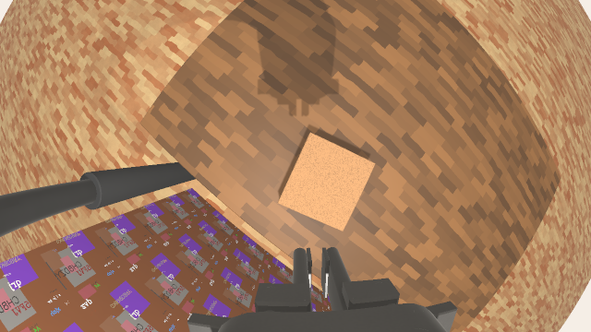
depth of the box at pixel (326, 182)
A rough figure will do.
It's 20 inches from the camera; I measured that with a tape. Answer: 20 inches
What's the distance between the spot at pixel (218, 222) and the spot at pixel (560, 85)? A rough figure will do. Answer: 154 inches
